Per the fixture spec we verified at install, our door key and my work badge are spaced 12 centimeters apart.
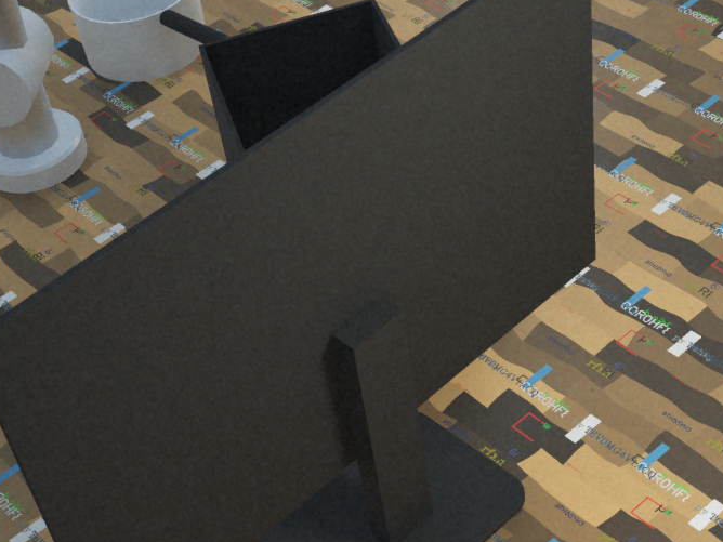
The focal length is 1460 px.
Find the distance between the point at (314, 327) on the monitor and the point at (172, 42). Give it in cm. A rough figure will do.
Approx. 87 centimeters

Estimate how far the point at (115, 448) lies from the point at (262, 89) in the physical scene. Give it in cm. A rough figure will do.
Approx. 69 centimeters

